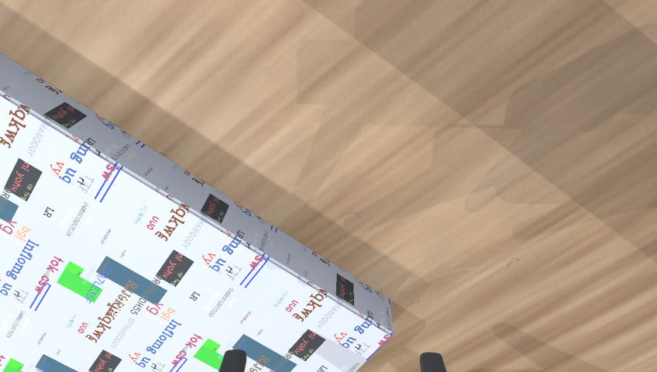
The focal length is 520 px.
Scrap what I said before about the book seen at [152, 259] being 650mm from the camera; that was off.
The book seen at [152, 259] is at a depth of 178mm.
